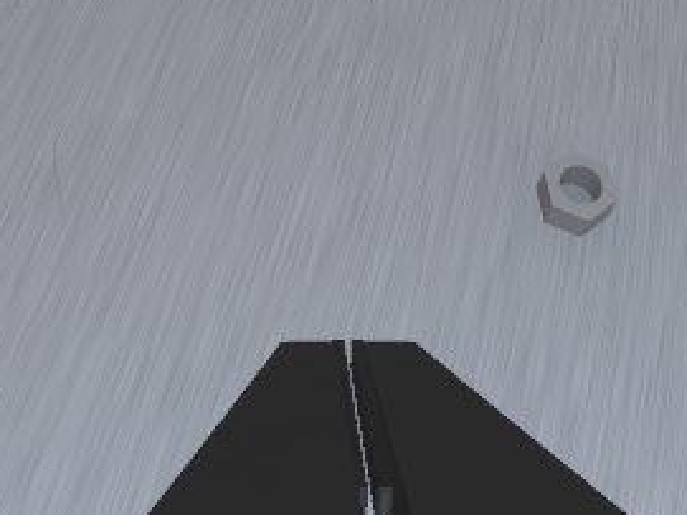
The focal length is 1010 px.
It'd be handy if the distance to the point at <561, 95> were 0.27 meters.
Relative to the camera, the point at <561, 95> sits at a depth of 0.25 meters.
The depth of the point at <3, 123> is 0.23 meters.
